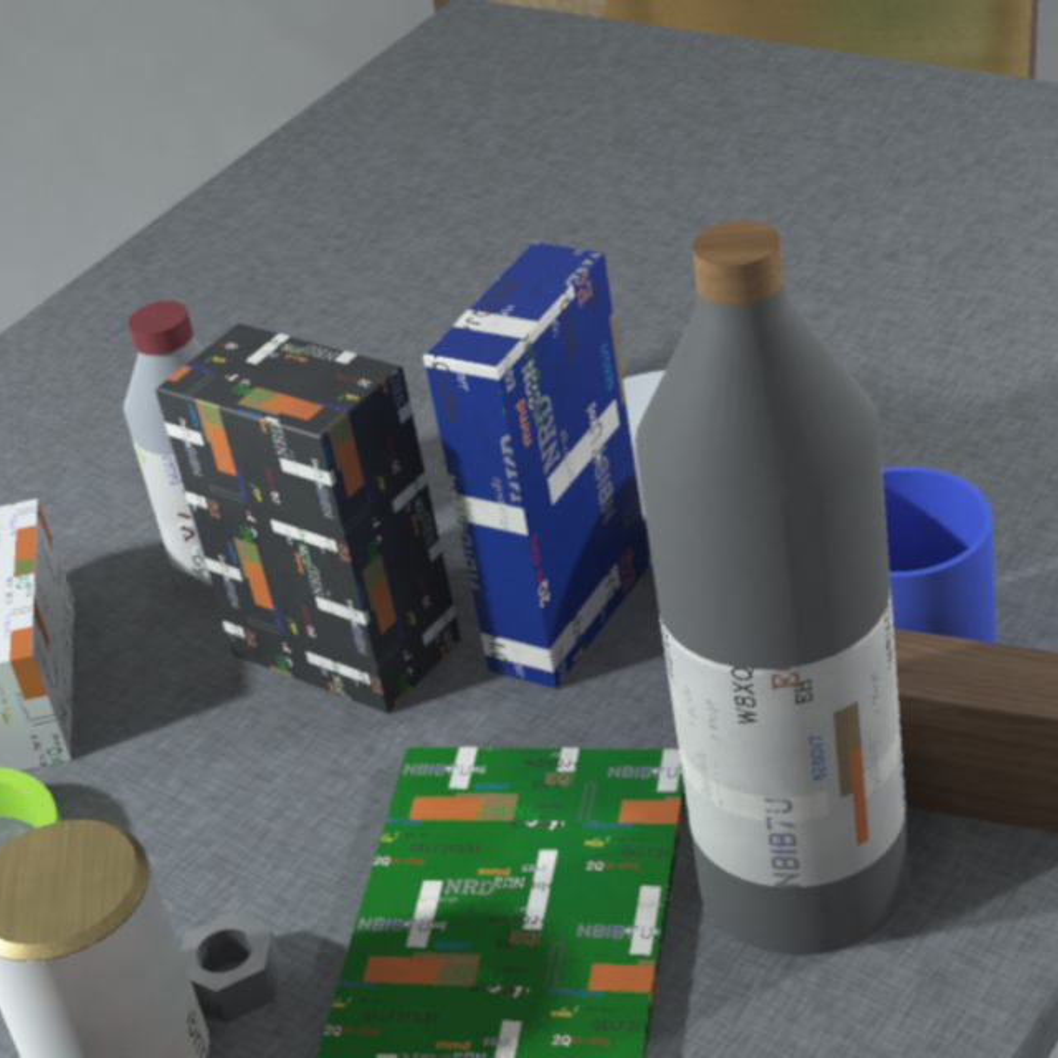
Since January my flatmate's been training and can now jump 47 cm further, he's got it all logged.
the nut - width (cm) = 4
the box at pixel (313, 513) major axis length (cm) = 19
